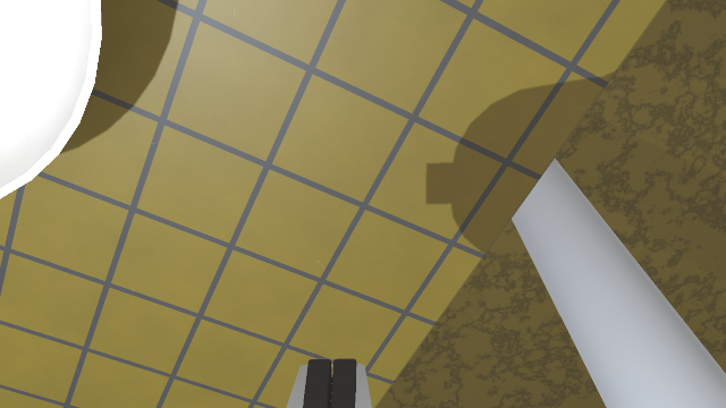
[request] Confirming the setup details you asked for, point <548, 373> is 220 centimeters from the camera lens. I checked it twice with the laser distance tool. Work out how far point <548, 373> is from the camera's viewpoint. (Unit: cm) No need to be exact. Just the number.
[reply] 220
